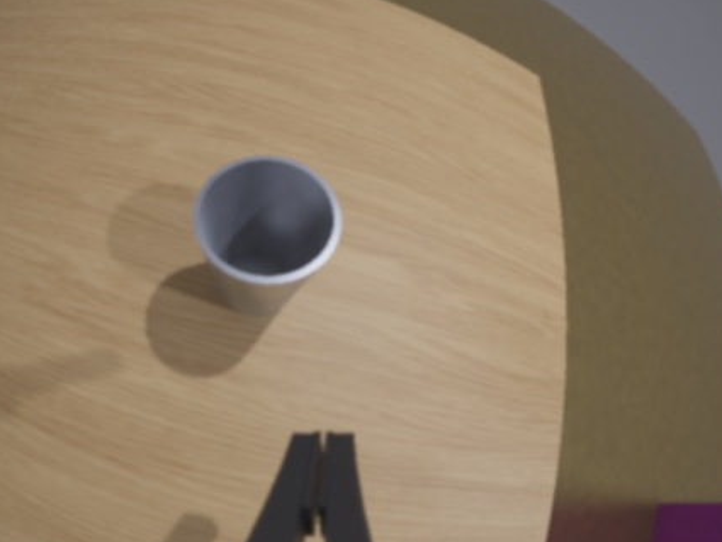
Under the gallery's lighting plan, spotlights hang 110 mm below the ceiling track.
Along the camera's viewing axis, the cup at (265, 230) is 232 mm out.
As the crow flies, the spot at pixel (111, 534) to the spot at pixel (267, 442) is 120 mm.
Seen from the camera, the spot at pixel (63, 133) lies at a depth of 243 mm.
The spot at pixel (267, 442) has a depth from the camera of 208 mm.
